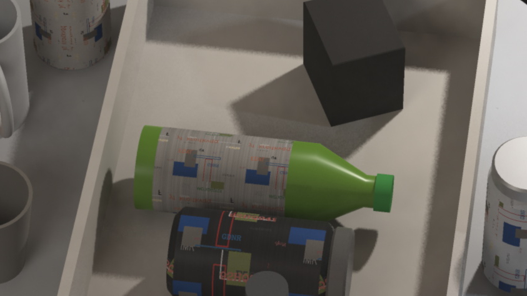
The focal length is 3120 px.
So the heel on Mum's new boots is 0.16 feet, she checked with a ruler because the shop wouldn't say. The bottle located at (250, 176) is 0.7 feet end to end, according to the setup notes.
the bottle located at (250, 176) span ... 0.7 feet
